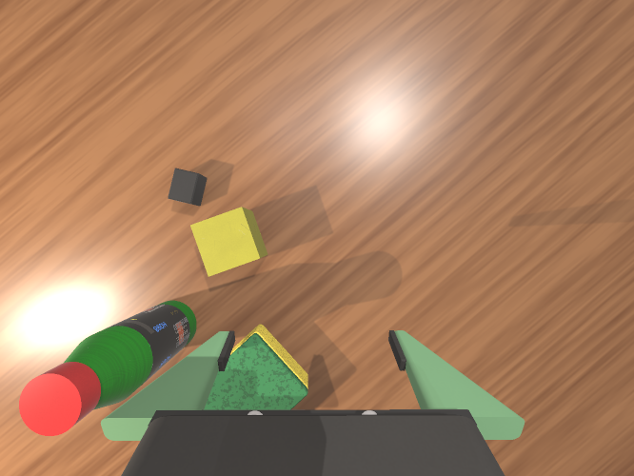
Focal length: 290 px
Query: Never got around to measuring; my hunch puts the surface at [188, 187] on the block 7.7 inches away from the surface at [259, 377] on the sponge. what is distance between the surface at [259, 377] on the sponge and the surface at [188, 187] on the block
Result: about 6.5 inches
